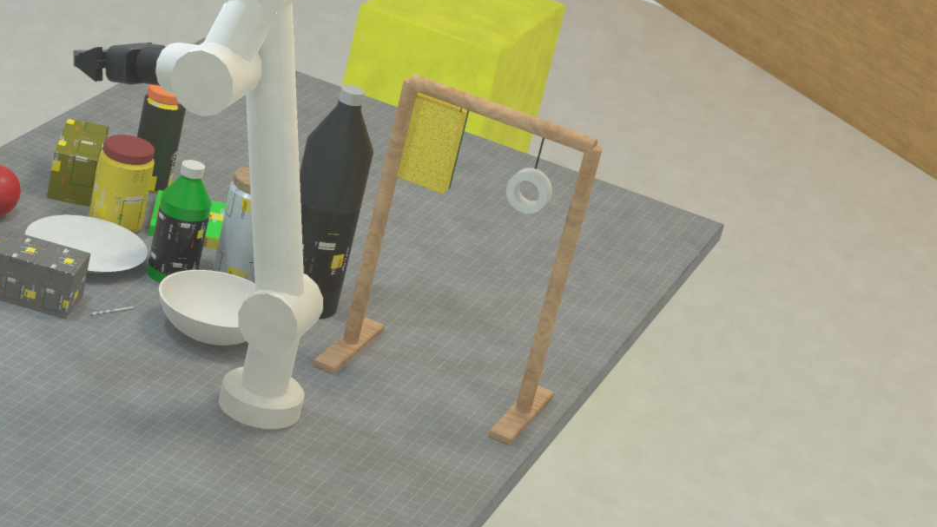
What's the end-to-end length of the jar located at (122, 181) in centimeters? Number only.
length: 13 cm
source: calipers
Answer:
13
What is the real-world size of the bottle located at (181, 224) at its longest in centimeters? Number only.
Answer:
17
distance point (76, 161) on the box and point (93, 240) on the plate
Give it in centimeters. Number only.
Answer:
14
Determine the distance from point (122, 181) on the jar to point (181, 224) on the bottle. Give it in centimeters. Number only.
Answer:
16
